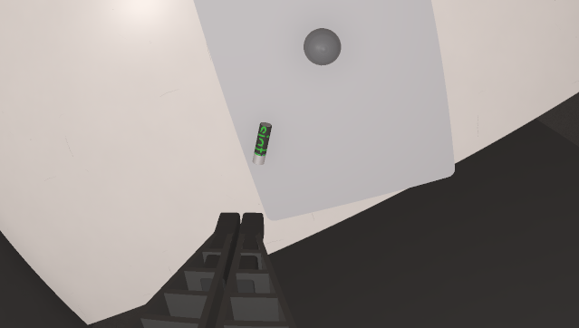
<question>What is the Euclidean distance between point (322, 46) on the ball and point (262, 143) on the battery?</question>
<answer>about 0.135 m</answer>
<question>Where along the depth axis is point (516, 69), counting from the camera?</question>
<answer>about 0.407 m</answer>
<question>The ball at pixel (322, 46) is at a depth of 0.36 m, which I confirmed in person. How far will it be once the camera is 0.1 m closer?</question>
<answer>0.26 m</answer>
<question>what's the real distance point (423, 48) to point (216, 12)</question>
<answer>about 0.235 m</answer>
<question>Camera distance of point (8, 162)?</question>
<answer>about 0.468 m</answer>
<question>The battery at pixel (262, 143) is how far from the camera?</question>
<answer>about 0.433 m</answer>
